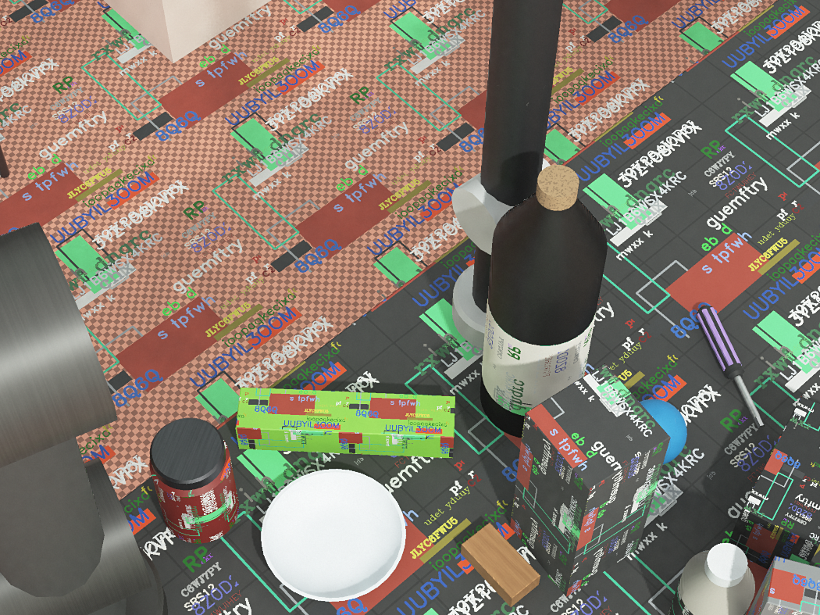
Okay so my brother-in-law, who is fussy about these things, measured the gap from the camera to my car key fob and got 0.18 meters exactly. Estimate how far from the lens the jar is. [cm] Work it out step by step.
True size ≈ 6.2 cm
Edge pixels: (155, 490), (232, 470)
Size in pixels = √((232 - 155)² + (490 - 470)²) = 80 px
Focal length ≈ 1610 px
Distance from the camera = focal length × true size / size in pixels = 1610 × 6.2 / 80 = 124.8 cm
